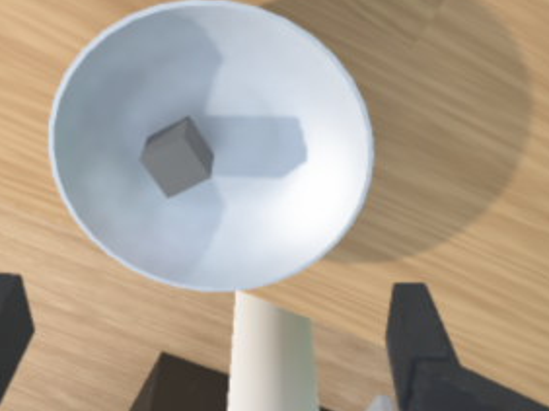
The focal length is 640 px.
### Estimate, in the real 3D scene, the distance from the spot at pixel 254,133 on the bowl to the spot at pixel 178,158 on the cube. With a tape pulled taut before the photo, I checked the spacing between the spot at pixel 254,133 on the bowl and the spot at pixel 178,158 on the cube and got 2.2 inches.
2.2 inches

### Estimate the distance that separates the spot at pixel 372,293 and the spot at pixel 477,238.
3.5 inches

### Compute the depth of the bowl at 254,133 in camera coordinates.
16.4 inches

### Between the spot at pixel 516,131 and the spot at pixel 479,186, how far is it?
1.7 inches

